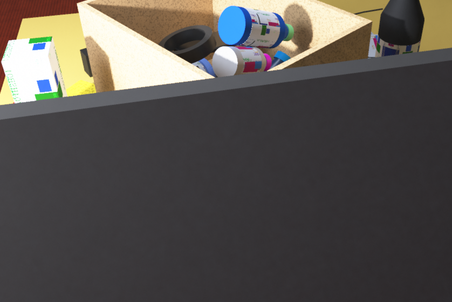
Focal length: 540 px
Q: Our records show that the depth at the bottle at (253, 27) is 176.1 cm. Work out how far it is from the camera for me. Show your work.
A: Distance from the camera = 176.1 cm (given)
Answer: 176.1 cm
